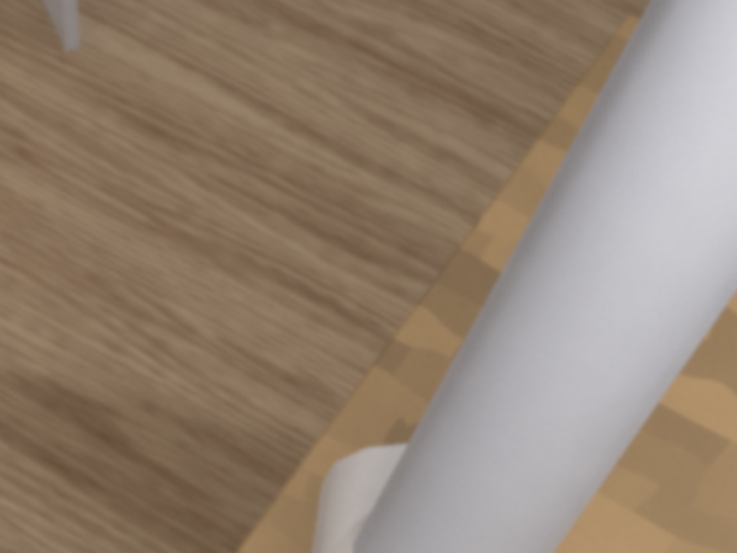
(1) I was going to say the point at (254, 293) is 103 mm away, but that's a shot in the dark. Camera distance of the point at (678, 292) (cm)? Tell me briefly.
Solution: Estimated at 85.4 cm.
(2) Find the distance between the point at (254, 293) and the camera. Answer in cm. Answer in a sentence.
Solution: The depth is 244.6 cm.
